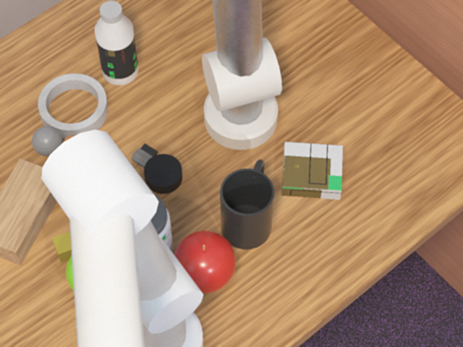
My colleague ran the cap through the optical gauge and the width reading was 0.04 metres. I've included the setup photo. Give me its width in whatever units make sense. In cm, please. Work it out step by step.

Real size ≈ 4.0 cm (from the question)
So the width is 4.0 cm.
